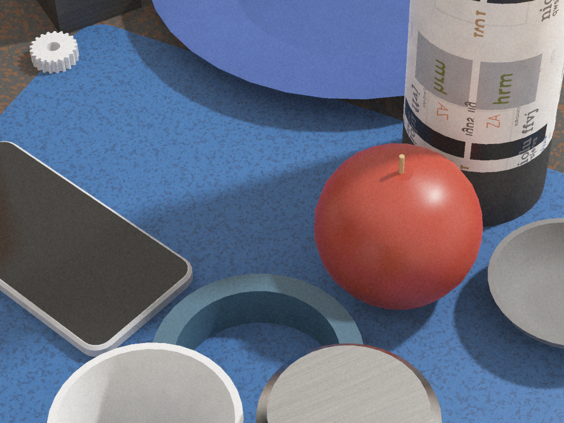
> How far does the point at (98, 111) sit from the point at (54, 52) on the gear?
approx 5 centimeters
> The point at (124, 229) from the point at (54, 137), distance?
Around 8.9 centimeters, point to point.
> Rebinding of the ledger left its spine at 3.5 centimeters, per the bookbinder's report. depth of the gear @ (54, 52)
Approximately 80.5 centimeters.
